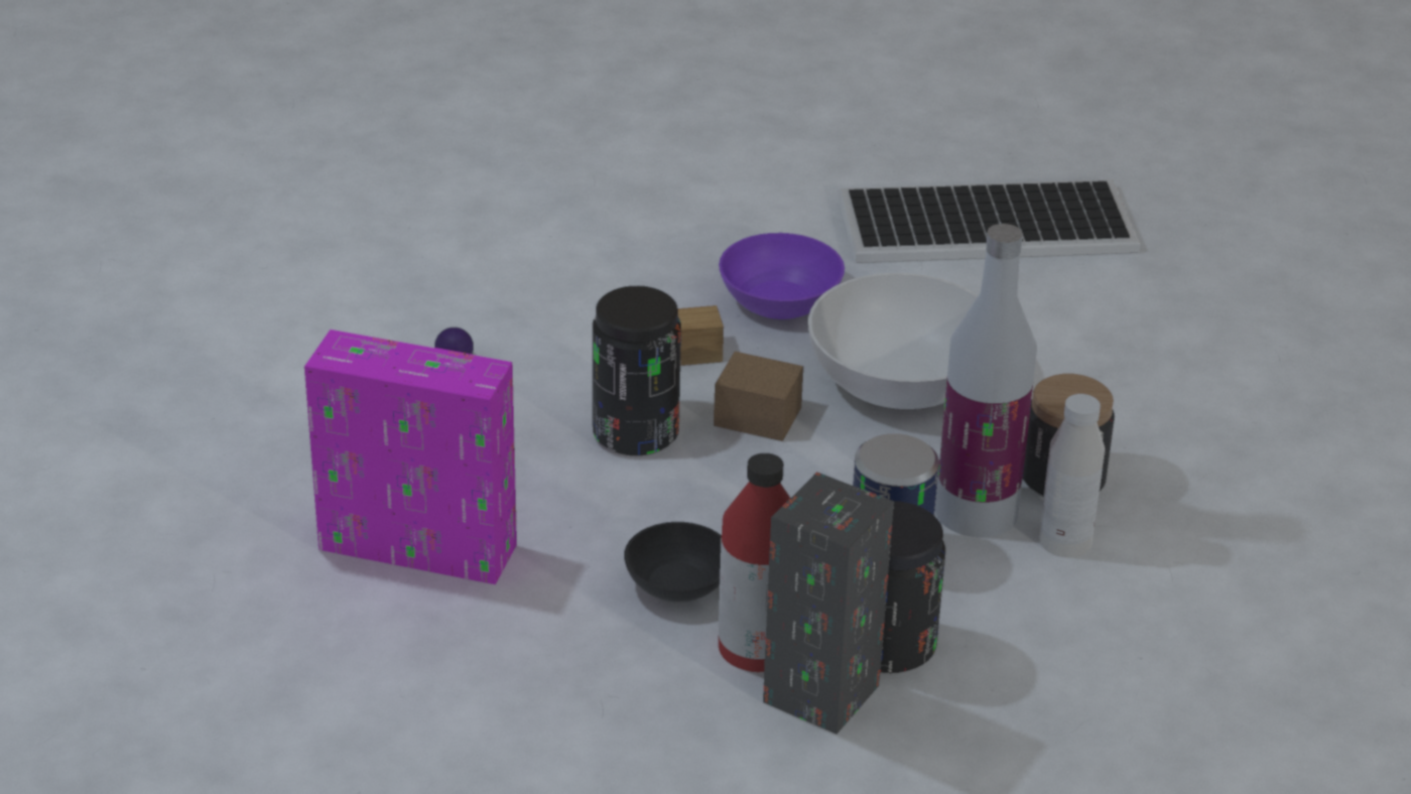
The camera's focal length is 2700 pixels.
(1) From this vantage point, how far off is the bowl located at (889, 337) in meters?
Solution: Depth: 2.68 m.
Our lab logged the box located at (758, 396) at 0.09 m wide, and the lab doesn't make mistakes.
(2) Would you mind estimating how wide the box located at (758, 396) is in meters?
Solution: It's 0.09 m.
